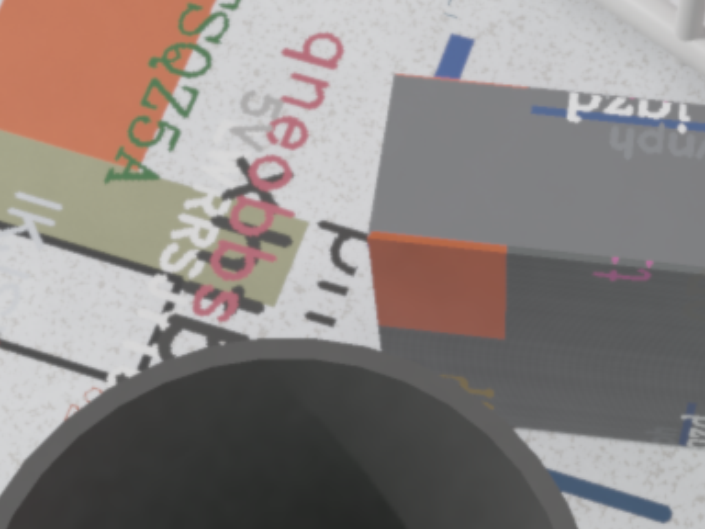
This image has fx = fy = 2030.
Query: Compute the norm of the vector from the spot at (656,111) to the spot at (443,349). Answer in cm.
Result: 5.5 cm
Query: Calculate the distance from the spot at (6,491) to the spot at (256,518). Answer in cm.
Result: 5.2 cm
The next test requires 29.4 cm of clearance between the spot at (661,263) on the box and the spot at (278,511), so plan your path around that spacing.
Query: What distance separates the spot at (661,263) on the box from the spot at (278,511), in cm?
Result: 6.8 cm
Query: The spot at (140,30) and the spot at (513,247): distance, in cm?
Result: 13 cm
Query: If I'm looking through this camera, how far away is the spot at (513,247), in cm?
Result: 29.6 cm
